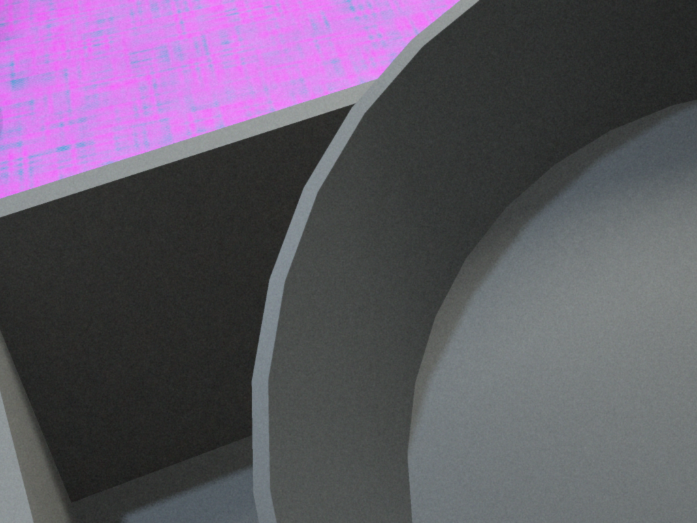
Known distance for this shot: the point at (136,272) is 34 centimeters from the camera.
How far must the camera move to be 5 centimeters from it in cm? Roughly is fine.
29 centimeters

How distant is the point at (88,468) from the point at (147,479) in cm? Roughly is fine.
2 centimeters

